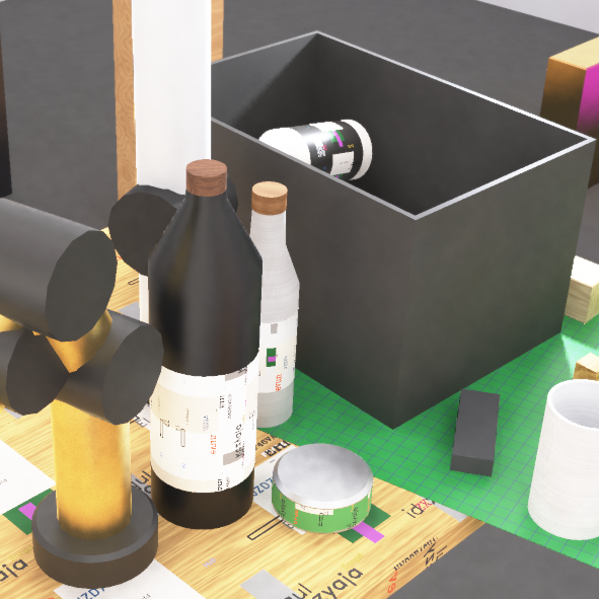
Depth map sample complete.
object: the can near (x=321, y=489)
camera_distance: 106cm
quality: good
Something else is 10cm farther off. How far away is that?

It works out to 116cm.

